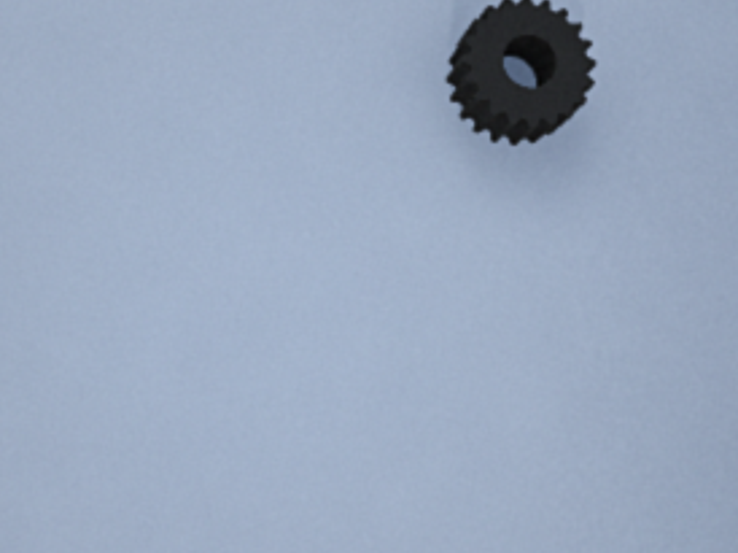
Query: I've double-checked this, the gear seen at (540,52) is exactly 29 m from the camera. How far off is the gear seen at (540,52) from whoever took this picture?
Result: 29 m can't be right. It looks like about 29 centimetres.
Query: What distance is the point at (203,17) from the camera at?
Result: ~29 centimetres
